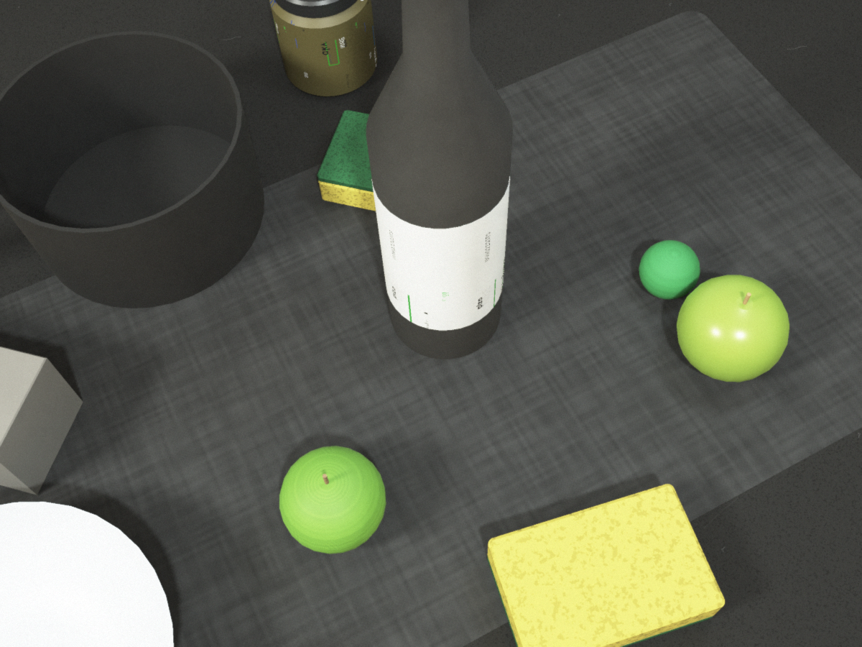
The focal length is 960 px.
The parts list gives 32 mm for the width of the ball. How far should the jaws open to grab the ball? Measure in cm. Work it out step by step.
Real size ≈ 3.2 cm (your figure)
There's nothing to calculate: the width is 3.2 cm.
